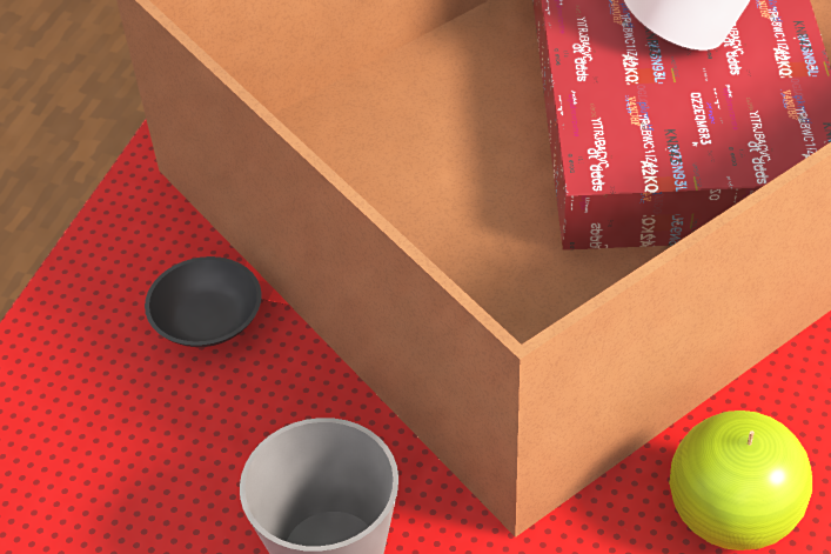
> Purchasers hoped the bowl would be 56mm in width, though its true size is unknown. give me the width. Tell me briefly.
The bowl has a width of 75mm.
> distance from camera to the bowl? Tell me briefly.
The bowl is at a depth of 966mm.
